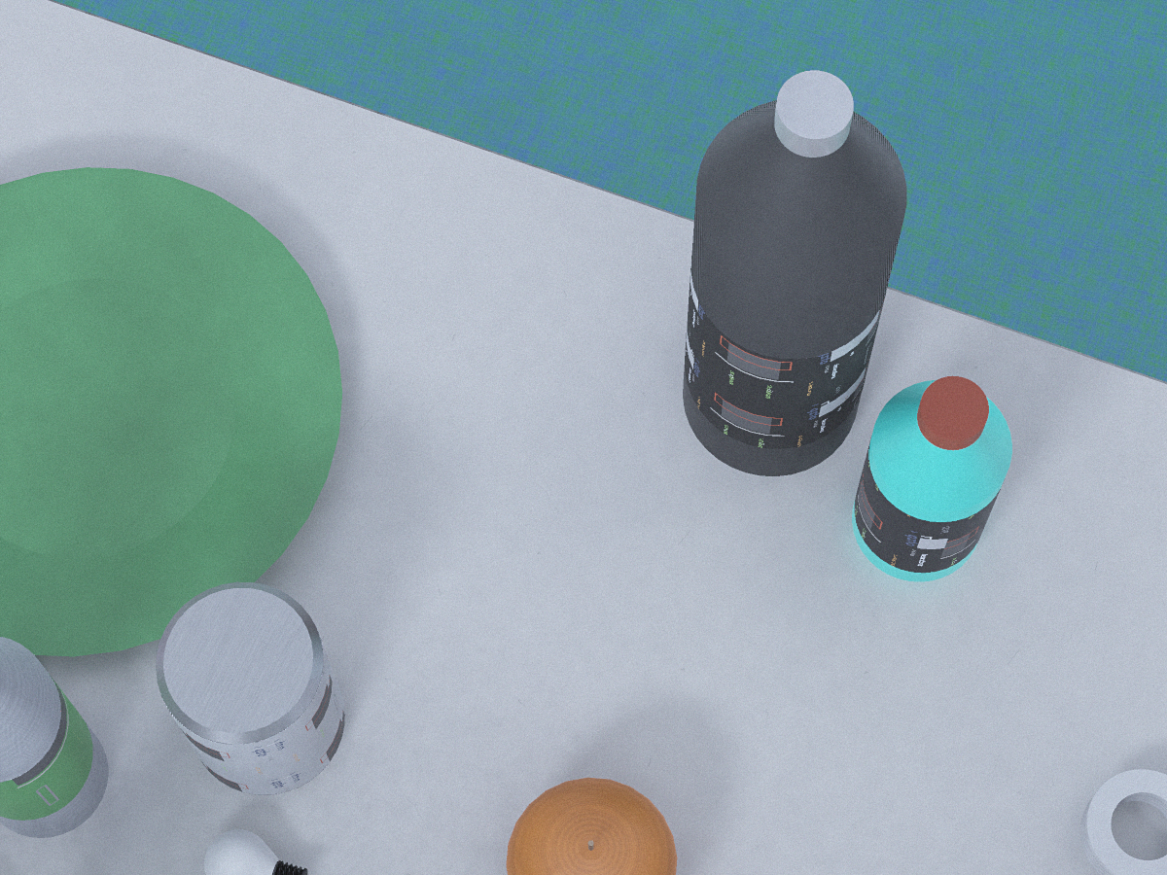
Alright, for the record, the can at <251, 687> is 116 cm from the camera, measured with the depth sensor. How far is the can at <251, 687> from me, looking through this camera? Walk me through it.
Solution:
Depth ≈ 116.0 cm (from the question)
There's nothing to calculate: the depth is 116.0 cm.
